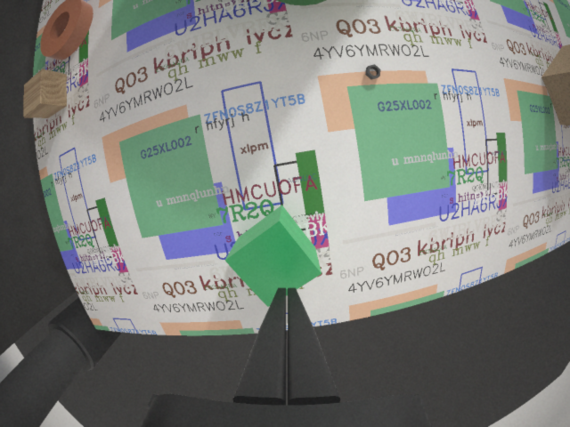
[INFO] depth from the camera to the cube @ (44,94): 12.5 cm.
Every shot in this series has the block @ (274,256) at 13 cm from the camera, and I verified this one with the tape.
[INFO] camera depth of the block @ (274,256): 13 cm.
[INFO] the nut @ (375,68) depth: 13.5 cm.
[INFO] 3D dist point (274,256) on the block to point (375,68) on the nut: 13.4 cm.
